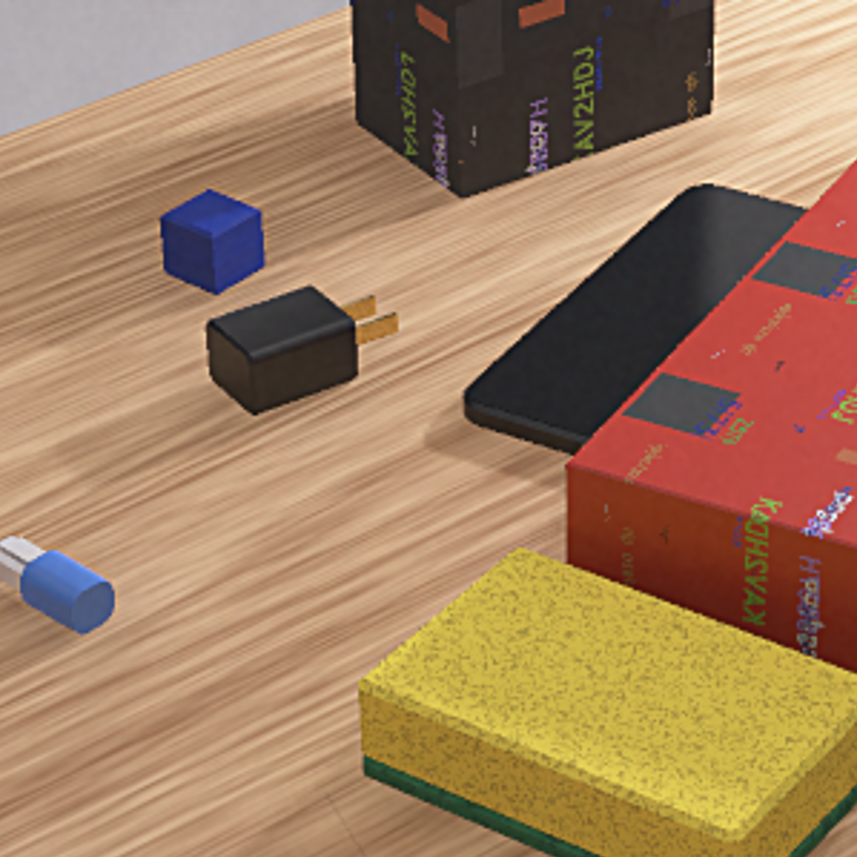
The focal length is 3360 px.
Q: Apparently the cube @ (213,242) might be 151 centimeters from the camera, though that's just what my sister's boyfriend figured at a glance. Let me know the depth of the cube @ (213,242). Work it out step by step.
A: Actual size ≈ 3.2 cm
Edges: (161, 245), (262, 238)
Size in the image = sqrt((262 - 161)^2 + (245 - 238)^2) = 101 px
Distance from the camera = focal length * actual size / size in the image = 3360 * 3.2 / 101 = 106.5 cm
